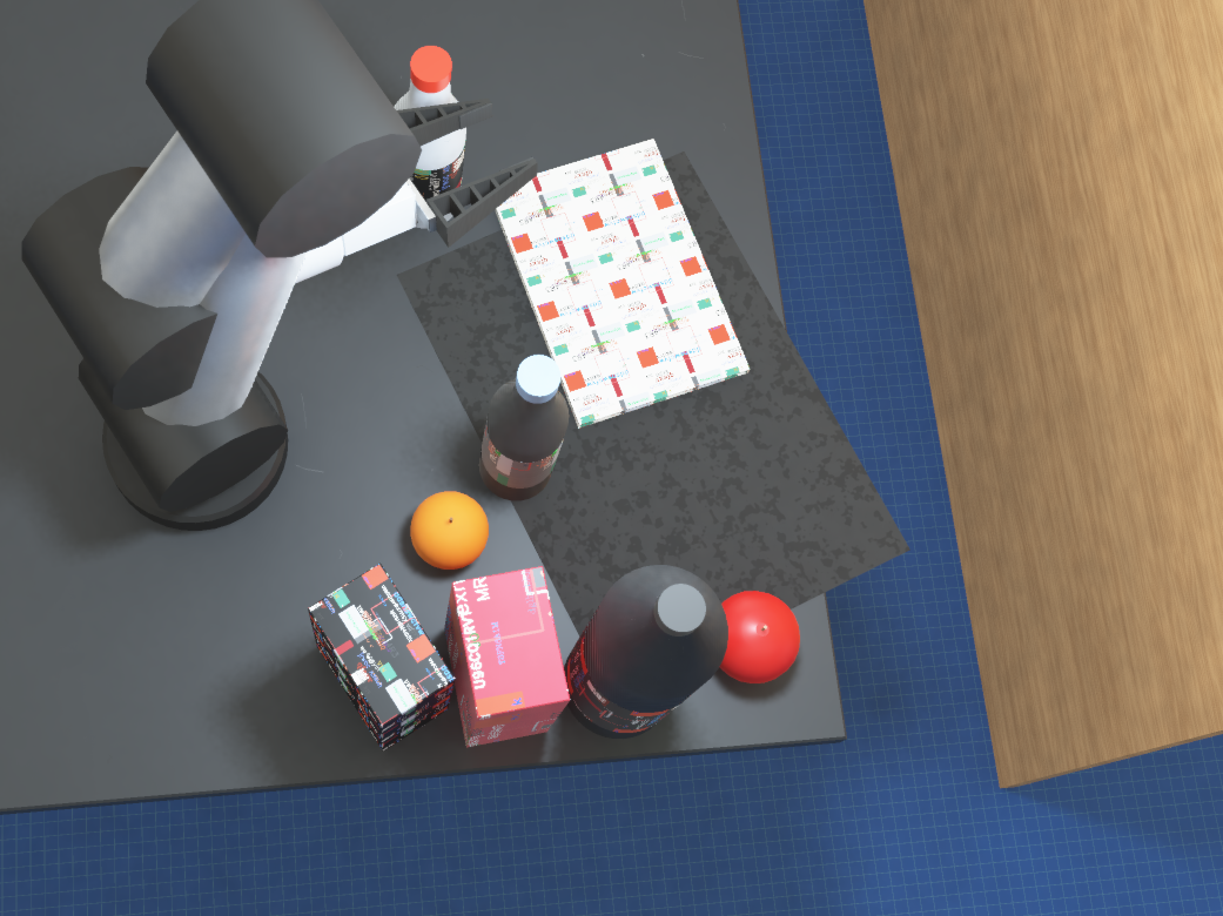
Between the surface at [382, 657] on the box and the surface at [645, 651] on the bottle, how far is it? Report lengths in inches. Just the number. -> 7.8
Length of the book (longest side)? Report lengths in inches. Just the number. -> 8.8
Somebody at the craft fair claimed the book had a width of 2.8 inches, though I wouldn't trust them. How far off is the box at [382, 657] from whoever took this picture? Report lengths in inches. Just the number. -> 46.4
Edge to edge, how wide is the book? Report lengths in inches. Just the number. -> 6
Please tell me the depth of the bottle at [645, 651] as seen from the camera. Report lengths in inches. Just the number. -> 42.7
